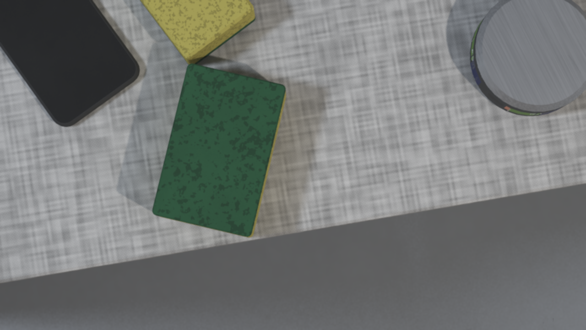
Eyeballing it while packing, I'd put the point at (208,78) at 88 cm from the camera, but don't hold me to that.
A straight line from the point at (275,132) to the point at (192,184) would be 6.7 cm long.
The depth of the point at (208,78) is 80.2 cm.
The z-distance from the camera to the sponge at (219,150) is 79.9 cm.
